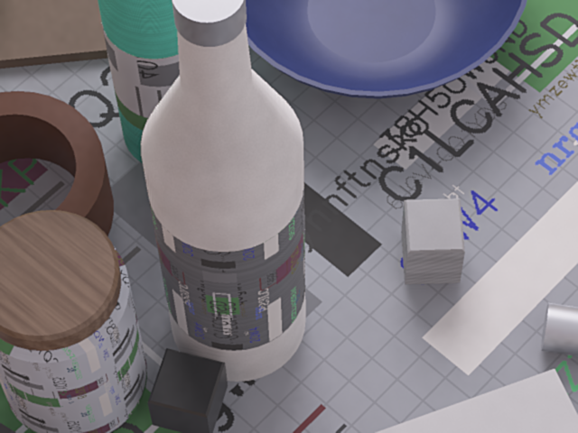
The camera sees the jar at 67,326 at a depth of 79.1 cm.
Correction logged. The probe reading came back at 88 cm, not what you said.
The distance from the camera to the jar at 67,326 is 88 cm.
